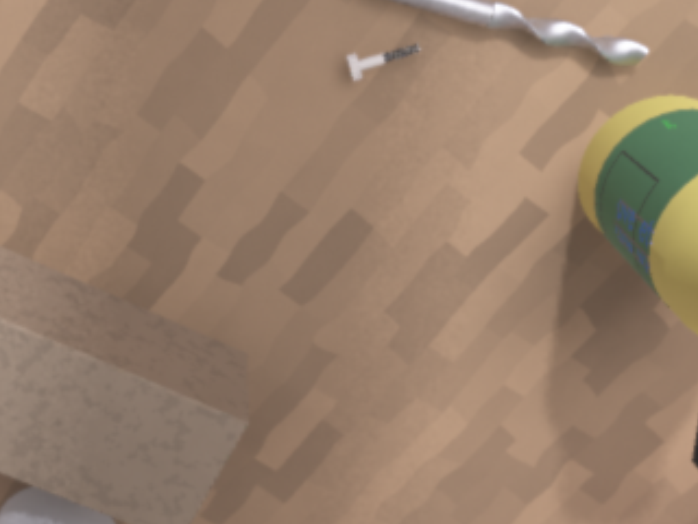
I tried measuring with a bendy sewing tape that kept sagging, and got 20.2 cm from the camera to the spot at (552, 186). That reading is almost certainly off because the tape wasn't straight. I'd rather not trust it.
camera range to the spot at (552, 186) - 31.1 cm
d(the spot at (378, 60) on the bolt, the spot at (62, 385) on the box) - 12.5 cm
